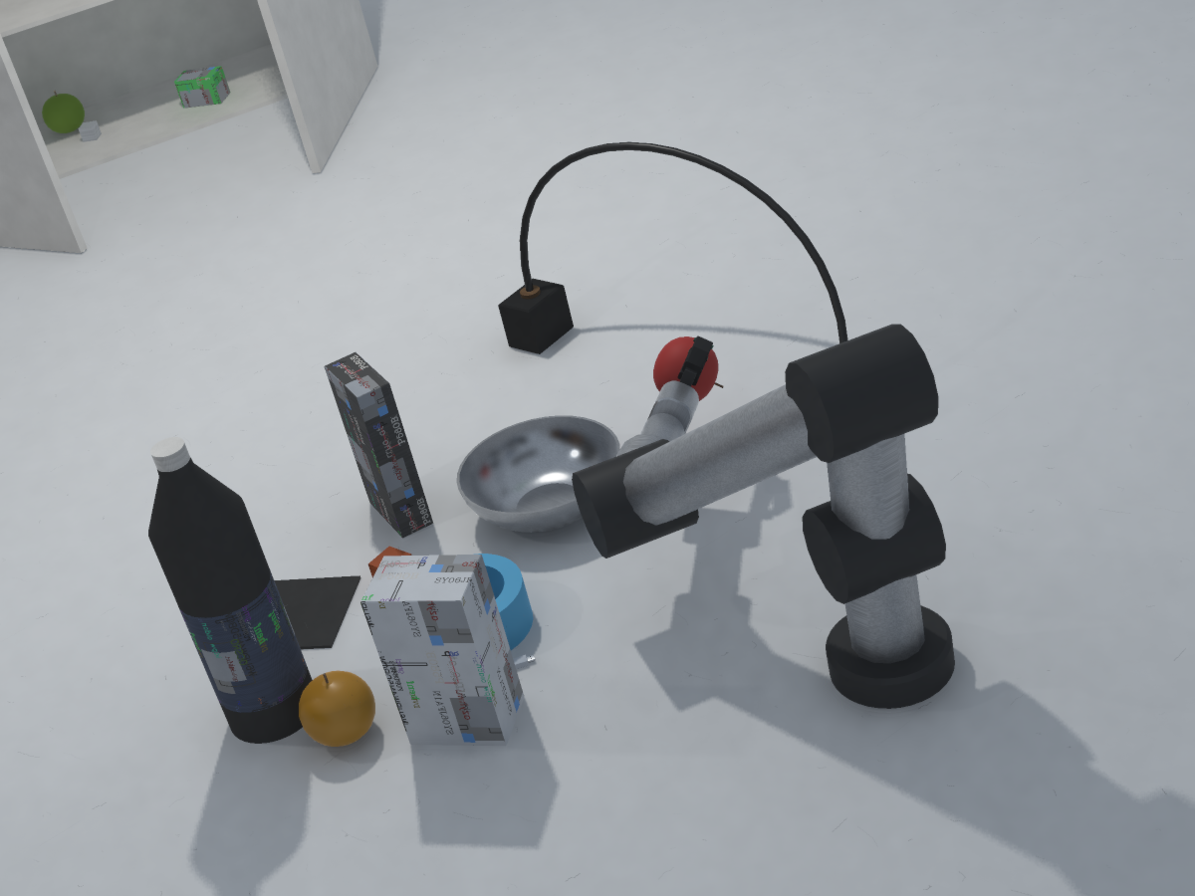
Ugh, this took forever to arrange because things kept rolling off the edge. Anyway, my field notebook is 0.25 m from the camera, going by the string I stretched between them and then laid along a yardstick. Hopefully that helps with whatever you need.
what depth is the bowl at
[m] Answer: The depth at the bowl is 1.95 m.
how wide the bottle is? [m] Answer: The physical width of the bottle comes out to 0.09 m.
